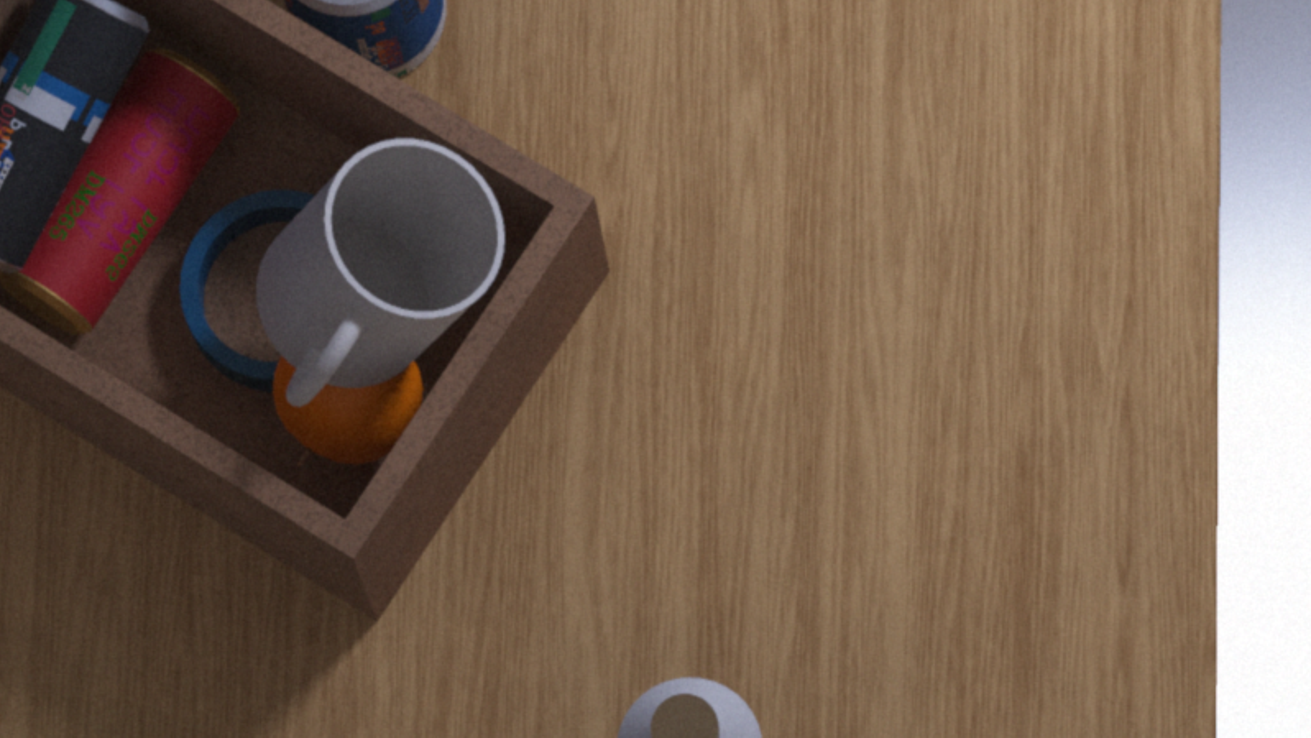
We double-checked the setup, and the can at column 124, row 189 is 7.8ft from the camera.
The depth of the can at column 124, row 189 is 7.8ft.
